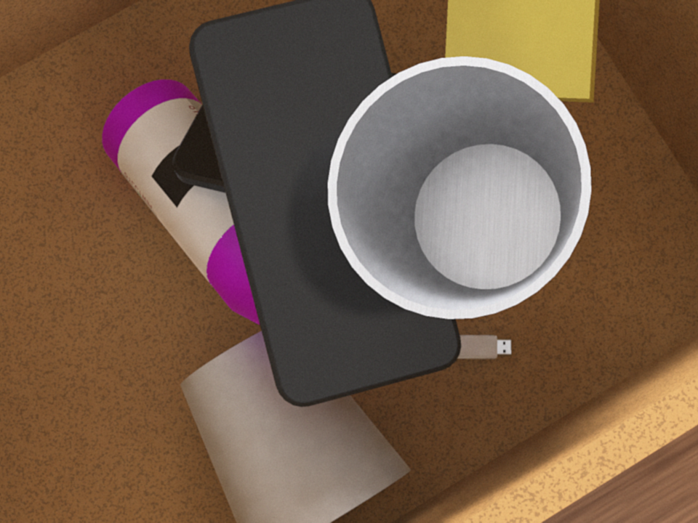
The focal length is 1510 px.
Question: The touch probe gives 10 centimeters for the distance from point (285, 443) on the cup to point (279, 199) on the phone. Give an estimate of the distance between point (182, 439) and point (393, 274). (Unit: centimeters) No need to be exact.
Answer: 19 centimeters

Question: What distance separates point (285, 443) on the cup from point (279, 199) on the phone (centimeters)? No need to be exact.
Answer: 10 centimeters

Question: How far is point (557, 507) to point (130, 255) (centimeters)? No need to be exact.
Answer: 28 centimeters

